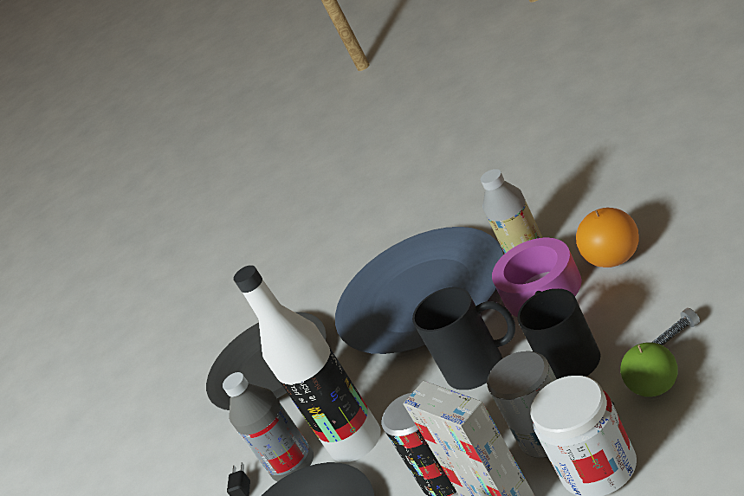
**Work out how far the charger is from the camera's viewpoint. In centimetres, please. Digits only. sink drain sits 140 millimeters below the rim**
147.4

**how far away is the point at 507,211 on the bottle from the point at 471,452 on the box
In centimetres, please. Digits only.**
46.3

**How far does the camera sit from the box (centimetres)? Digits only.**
117.7

